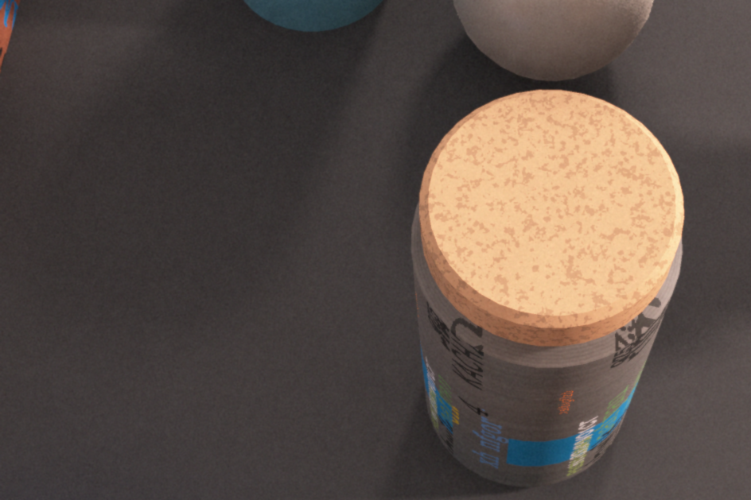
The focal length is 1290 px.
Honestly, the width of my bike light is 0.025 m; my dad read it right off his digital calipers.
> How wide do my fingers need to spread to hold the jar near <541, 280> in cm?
approx. 5.7cm
